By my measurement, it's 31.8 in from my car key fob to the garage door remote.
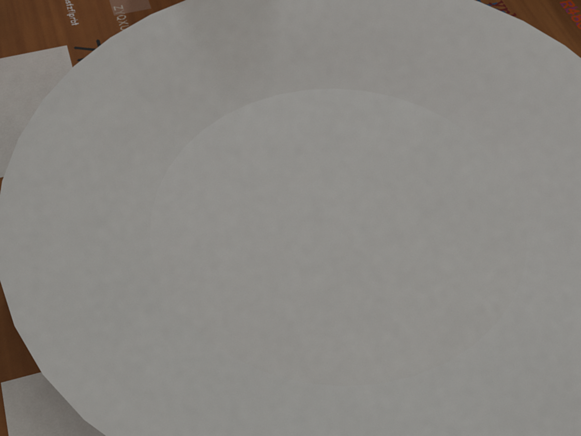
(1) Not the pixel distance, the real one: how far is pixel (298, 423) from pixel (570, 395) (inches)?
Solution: 3.5 in
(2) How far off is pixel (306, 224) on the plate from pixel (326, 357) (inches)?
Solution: 2.4 in
